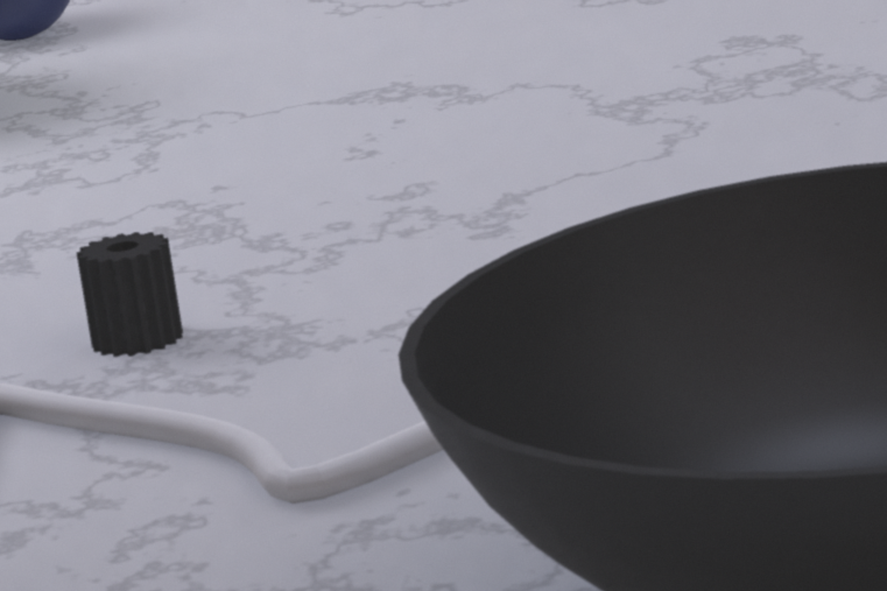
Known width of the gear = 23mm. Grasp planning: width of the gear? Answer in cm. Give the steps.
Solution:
True span ≈ 2.3 cm (as stated)
There's nothing to calculate: the width is 2.3 cm.
